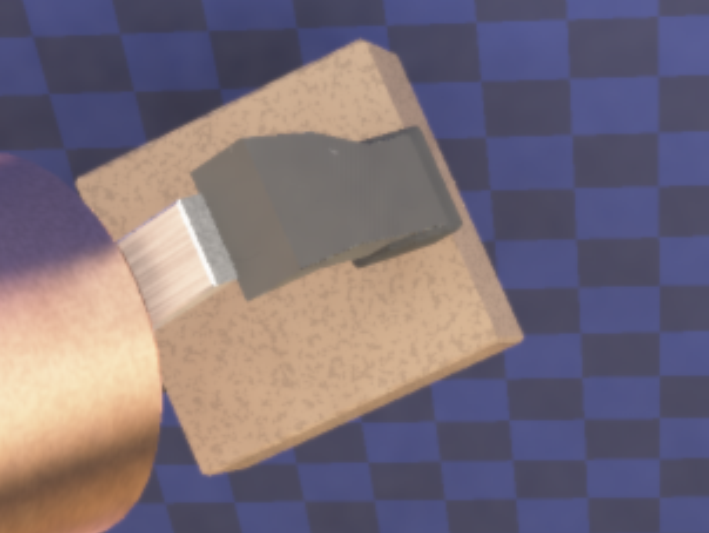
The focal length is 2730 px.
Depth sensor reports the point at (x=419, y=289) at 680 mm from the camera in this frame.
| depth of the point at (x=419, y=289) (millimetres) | 680 |
